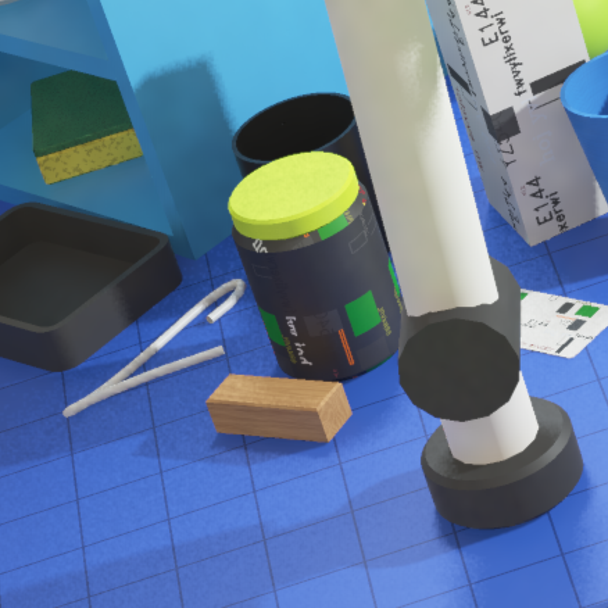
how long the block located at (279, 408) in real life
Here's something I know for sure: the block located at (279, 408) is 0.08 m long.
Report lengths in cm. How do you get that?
Actual size = 8.0 cm (given)
No estimate is needed, so the answer is 8.0 cm.
